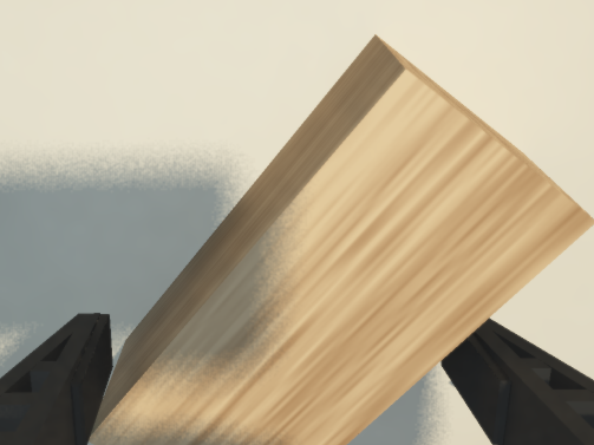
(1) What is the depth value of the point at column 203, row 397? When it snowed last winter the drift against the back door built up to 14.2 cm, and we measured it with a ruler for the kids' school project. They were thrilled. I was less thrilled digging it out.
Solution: 11.8 cm
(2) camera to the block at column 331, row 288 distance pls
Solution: 10.9 cm
